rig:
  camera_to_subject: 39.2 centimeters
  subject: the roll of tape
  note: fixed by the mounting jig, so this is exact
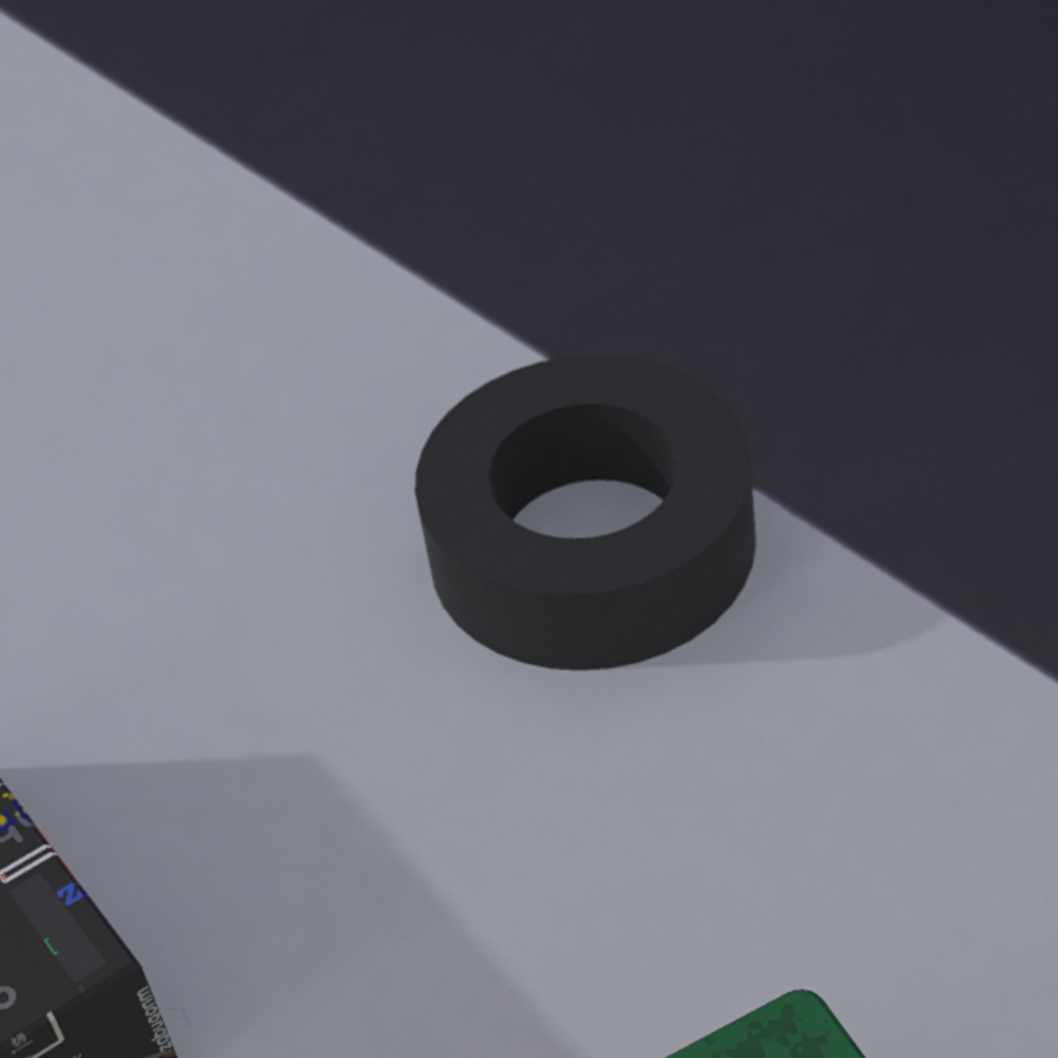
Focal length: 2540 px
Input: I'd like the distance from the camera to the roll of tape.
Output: 39.2 centimeters.
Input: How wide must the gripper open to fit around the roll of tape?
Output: 5.2 centimeters wide.
